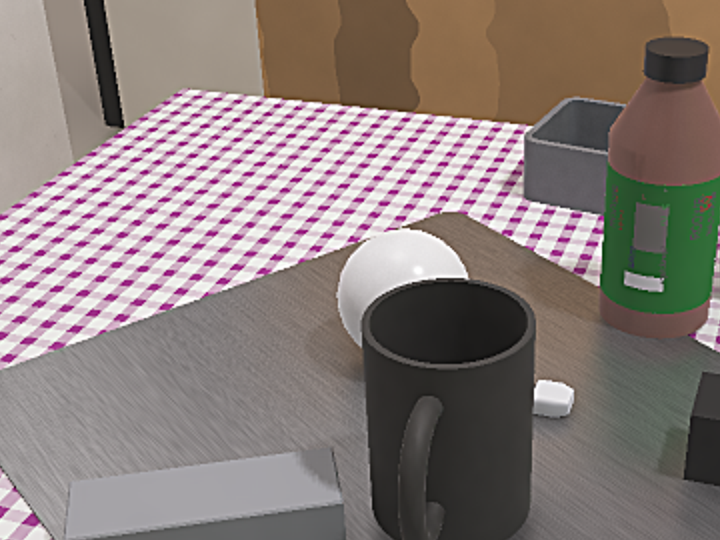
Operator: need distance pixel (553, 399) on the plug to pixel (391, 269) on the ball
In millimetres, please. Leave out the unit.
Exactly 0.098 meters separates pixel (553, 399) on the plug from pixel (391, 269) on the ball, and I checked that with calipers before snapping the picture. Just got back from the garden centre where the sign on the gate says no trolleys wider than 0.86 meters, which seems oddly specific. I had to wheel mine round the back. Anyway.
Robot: 98
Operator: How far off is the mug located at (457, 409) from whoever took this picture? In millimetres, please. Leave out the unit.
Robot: 435
